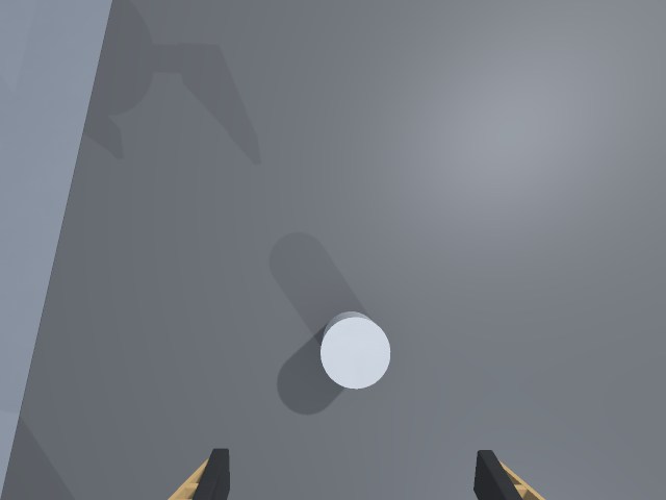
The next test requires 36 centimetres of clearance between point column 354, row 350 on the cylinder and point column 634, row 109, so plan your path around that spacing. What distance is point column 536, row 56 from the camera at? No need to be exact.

Relative to the camera, point column 536, row 56 sits at a depth of 33 centimetres.

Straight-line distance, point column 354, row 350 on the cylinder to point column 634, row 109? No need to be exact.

The straight-line distance between point column 354, row 350 on the cylinder and point column 634, row 109 is 33 centimetres.

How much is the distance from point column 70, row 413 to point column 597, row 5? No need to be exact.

From point column 70, row 413 to point column 597, row 5 it is 58 centimetres.

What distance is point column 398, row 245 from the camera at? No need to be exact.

The scene depth at point column 398, row 245 is 31 centimetres.

